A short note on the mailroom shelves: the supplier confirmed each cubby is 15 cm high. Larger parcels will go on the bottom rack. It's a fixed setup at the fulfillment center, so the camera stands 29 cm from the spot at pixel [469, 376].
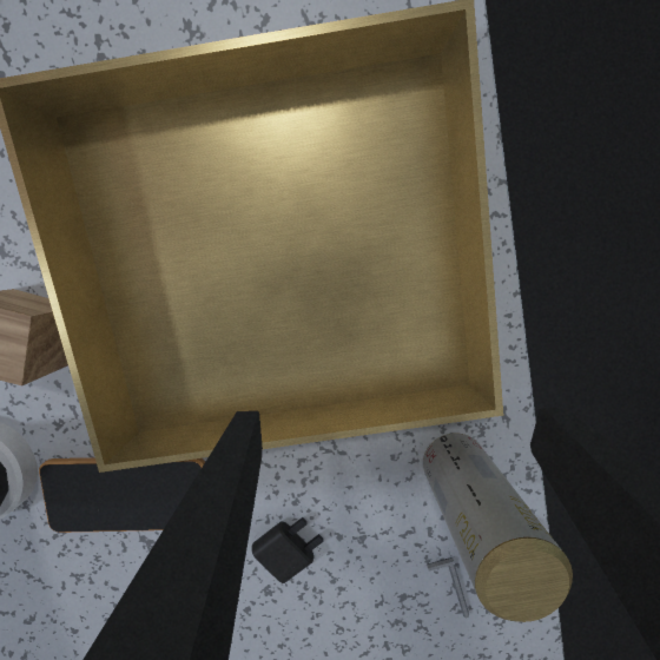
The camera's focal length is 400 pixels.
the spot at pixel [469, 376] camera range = 29 cm
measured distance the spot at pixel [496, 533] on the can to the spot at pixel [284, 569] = 18.1 cm
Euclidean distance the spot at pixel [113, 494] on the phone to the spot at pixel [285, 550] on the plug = 13.8 cm
